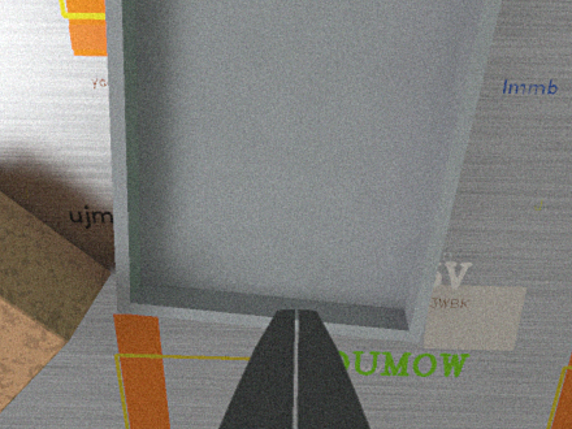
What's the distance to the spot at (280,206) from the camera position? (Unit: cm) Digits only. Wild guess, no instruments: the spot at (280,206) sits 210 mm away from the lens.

26.8

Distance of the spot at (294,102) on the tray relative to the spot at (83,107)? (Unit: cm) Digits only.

9.4

